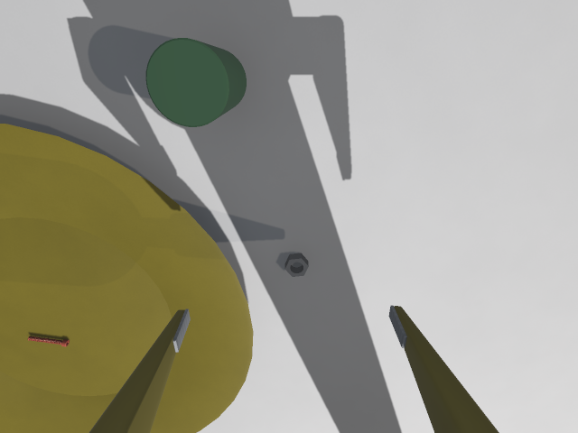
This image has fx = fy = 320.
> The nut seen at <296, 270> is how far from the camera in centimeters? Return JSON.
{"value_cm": 20.2}
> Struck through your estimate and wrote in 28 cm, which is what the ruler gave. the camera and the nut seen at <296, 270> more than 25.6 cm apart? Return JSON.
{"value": true}
